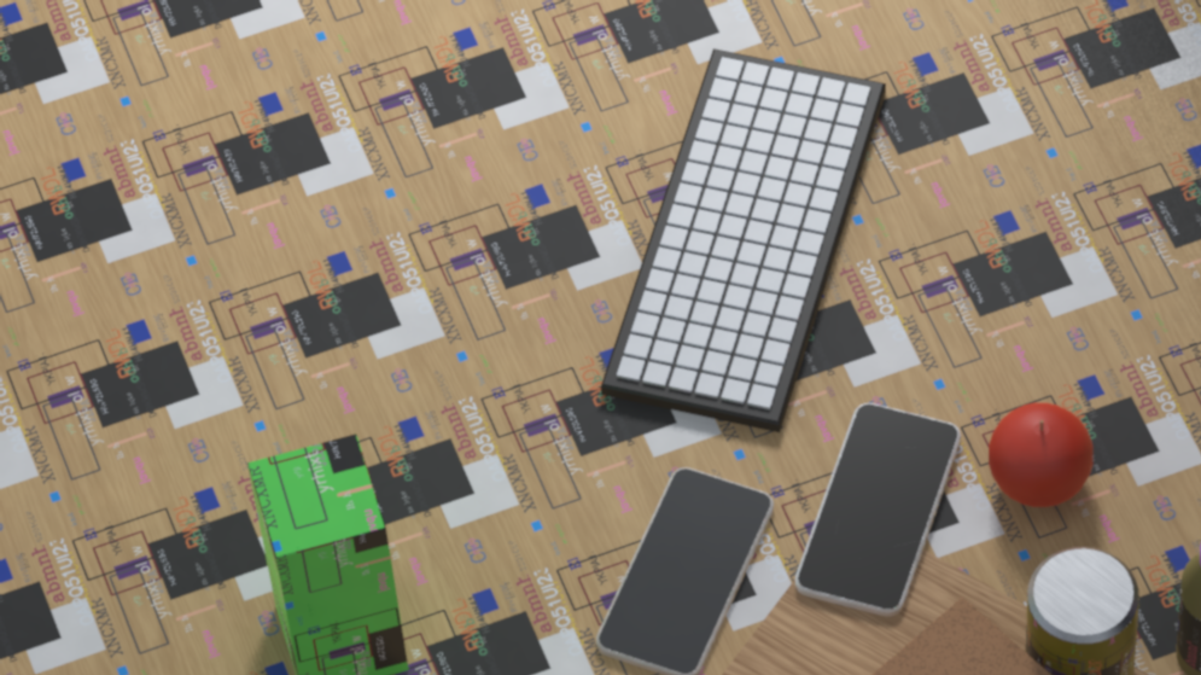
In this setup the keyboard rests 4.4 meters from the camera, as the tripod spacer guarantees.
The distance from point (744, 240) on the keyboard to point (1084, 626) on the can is 0.5 meters.
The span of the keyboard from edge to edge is 0.15 meters.
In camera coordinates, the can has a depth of 4.08 meters.
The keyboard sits 4.4 meters from the camera.
